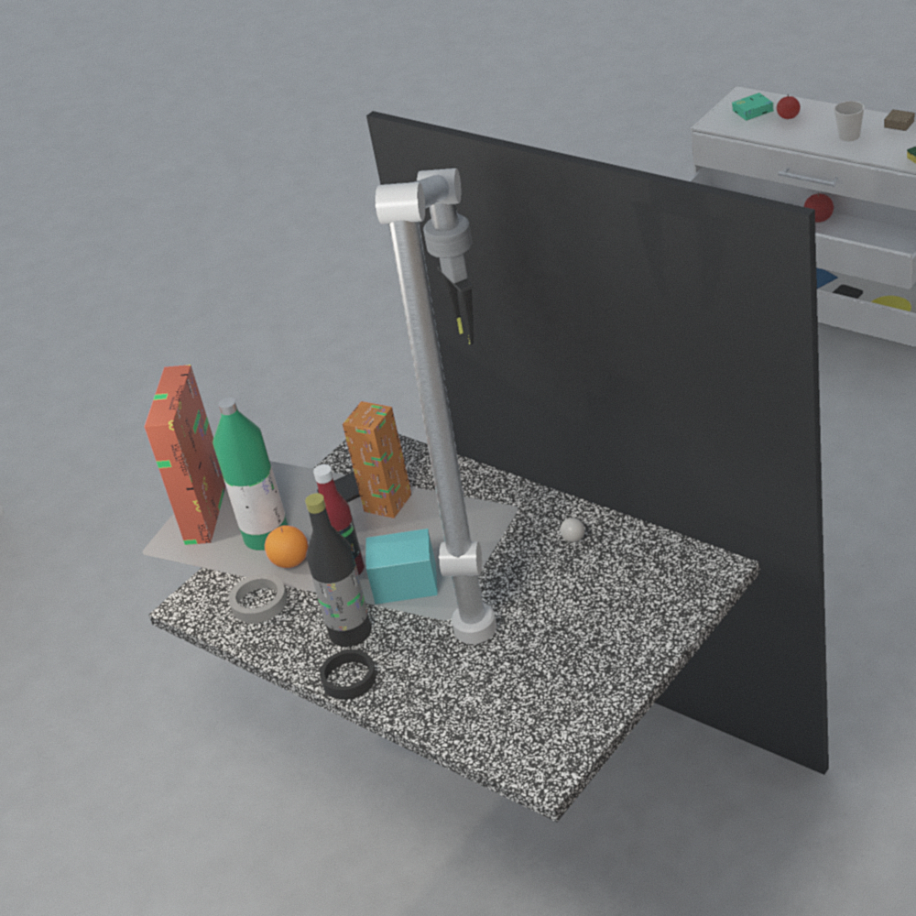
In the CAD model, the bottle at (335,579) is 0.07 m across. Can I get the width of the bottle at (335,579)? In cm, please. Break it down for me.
True size = 7.0 cm (given)
There's nothing to calculate: the width is 7.0 cm.
